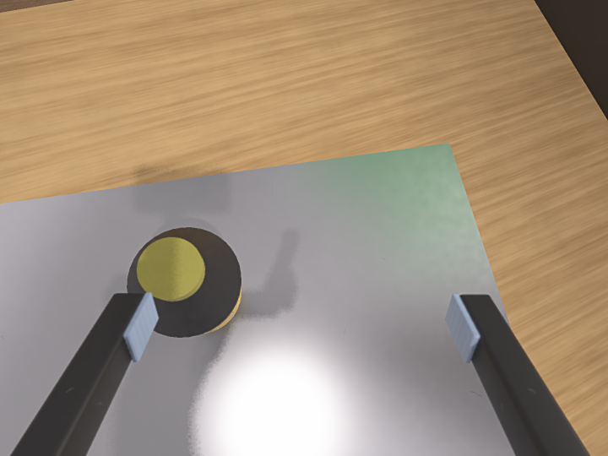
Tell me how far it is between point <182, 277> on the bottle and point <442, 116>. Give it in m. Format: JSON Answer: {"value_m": 0.377}
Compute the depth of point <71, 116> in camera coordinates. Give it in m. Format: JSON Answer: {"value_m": 0.36}
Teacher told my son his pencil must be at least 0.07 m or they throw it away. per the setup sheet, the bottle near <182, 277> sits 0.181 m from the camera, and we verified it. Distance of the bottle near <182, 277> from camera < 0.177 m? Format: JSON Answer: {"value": false}
